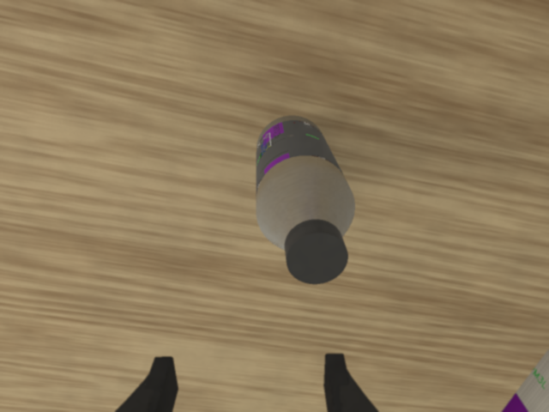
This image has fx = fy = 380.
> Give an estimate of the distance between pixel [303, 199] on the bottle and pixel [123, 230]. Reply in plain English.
I'd say 8.7 in.
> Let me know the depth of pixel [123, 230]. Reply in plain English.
Around 14 in.
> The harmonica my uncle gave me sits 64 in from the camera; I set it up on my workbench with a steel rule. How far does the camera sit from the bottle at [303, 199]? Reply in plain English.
Looks like 7.9 in.
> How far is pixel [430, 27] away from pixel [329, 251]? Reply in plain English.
My estimate is 8.2 in.
